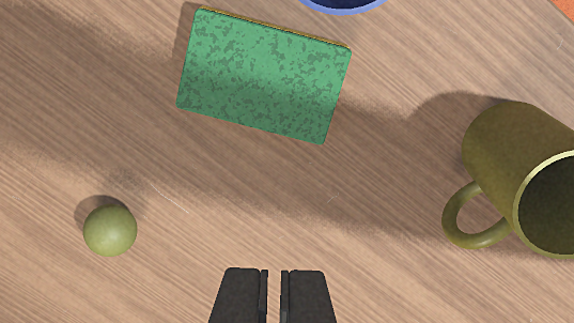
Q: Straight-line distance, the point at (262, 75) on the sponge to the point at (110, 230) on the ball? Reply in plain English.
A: Just about 15.6 centimetres.
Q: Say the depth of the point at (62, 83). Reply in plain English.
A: Its depth is about 41.4 centimetres.
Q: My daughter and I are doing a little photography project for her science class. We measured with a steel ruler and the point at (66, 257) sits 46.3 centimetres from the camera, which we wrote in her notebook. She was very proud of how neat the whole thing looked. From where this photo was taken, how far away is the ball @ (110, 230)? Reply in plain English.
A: The depth is 41.3 centimetres.
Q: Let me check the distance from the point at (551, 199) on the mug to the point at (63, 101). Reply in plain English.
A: I get 35.1 centimetres.
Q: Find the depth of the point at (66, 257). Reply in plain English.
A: According to the information above, 46.3 centimetres.
